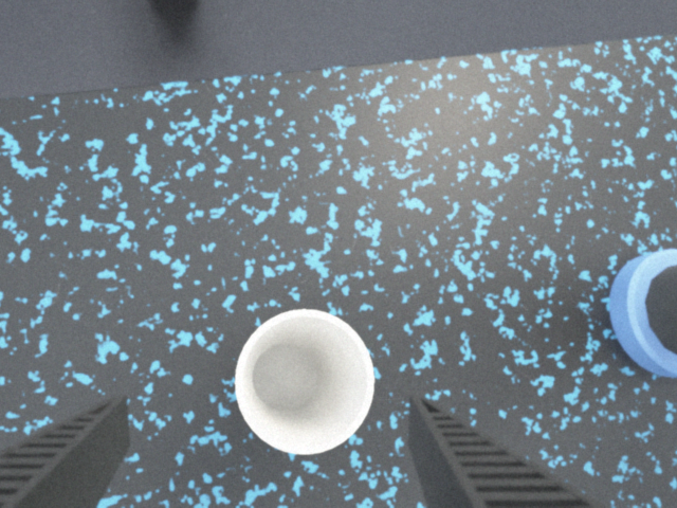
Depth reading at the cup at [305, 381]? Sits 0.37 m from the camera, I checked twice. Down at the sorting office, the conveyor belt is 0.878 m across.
0.37 m.
